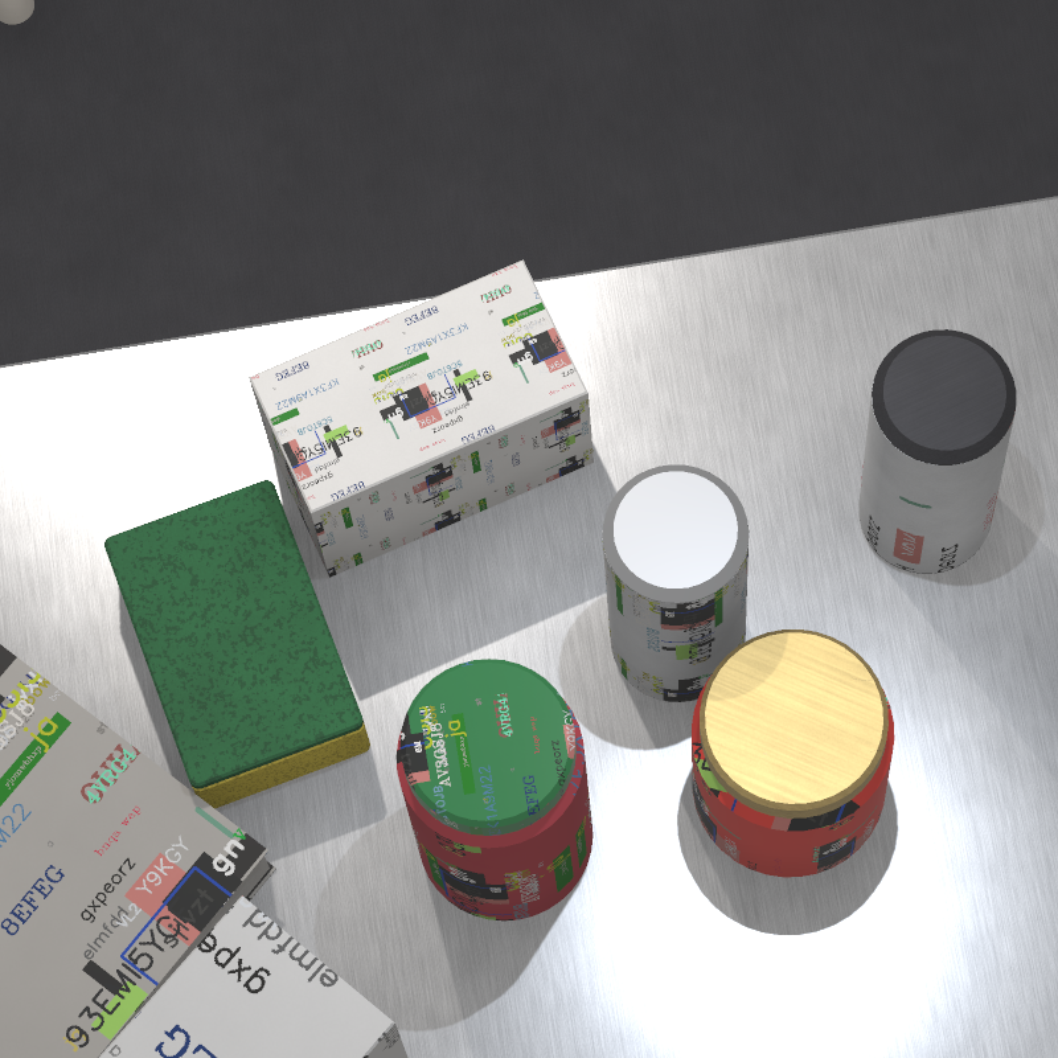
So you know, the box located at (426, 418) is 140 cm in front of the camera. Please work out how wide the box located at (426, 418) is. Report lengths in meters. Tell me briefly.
0.11 meters wide.
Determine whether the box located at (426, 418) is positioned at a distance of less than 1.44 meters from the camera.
yes
